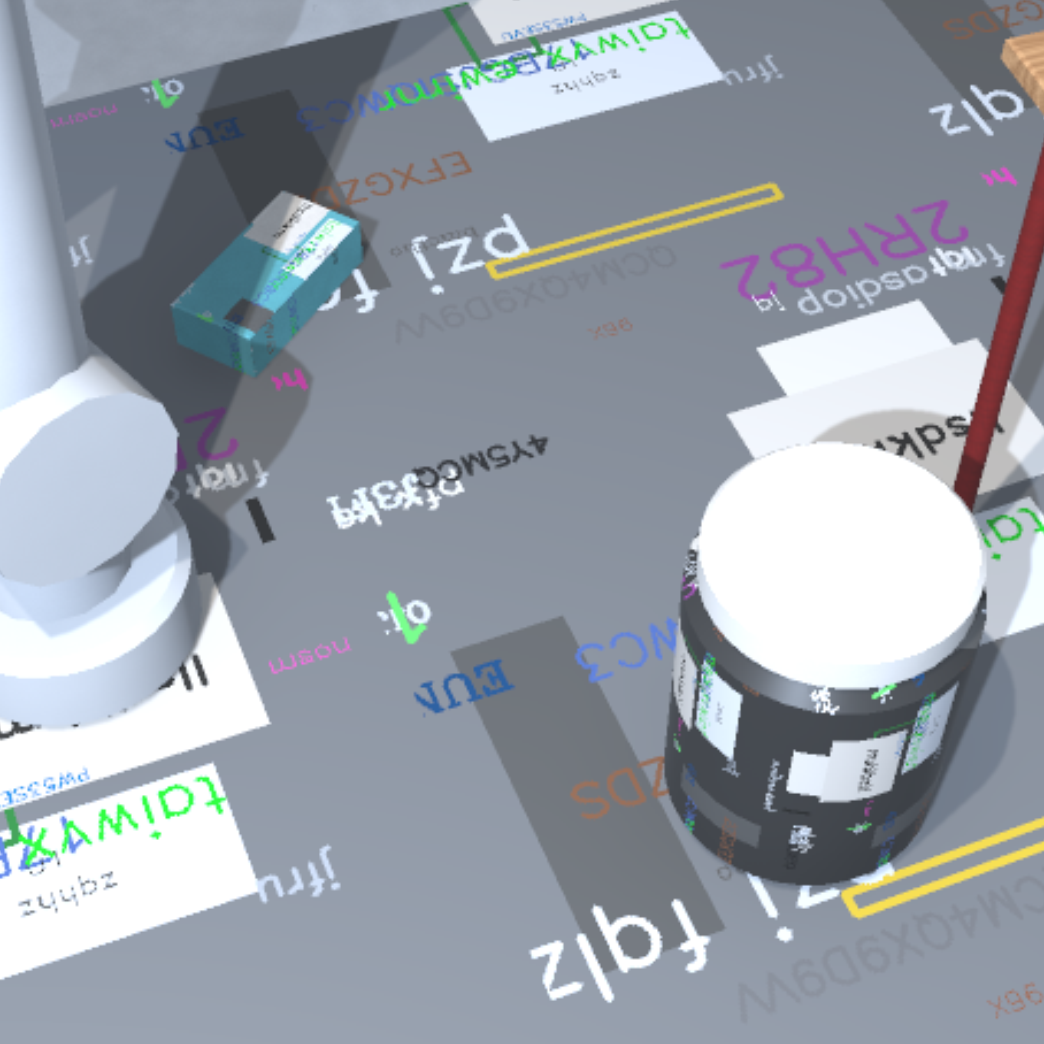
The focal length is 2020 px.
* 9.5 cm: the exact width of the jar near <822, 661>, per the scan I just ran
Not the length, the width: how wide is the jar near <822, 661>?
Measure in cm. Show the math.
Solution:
True size = 9.5 cm, as given
So the width is 9.5 cm.
